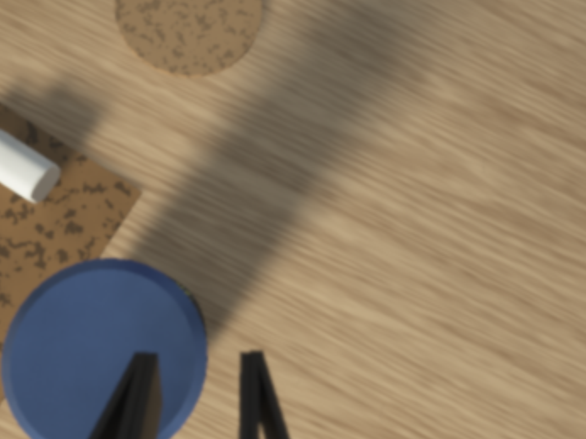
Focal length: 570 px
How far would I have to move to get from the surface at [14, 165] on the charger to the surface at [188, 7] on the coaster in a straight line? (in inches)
5.2 in.
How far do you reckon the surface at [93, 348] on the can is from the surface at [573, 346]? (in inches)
10.7 in.
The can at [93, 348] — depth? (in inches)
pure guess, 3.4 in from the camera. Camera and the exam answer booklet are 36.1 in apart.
7 in.
